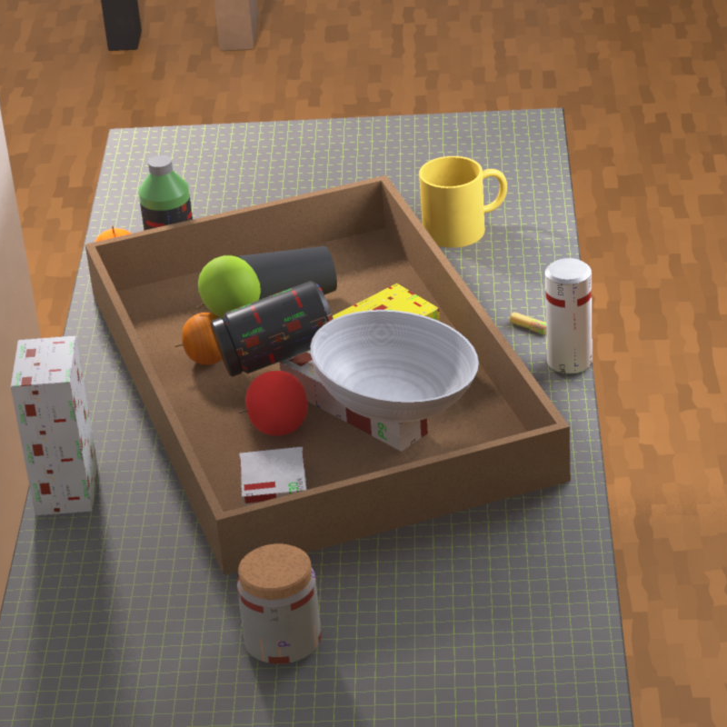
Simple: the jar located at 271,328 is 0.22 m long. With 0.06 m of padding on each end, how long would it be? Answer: Going by the figure you gave, it's 0.34 m.
